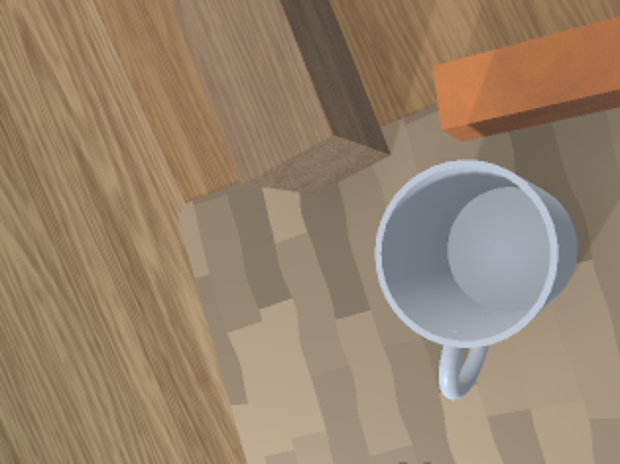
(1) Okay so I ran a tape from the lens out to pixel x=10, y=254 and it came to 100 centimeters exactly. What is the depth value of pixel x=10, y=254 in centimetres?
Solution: 100 centimeters.
